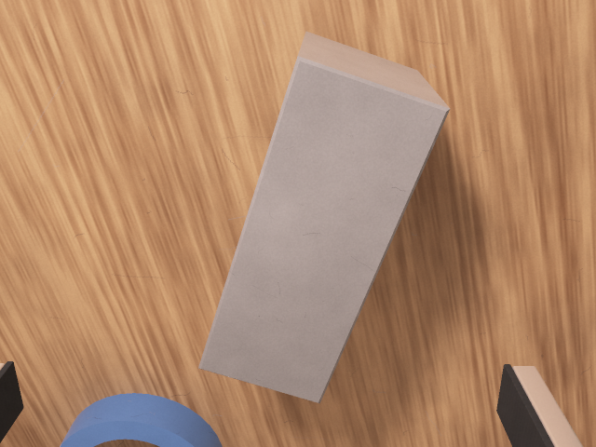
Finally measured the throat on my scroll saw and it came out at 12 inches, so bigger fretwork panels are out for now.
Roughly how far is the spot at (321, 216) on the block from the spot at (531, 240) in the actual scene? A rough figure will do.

6 inches.

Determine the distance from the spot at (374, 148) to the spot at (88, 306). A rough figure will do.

8 inches.

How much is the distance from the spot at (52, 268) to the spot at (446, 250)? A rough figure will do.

9 inches.

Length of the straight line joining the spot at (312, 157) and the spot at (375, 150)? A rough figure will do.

1 inch.

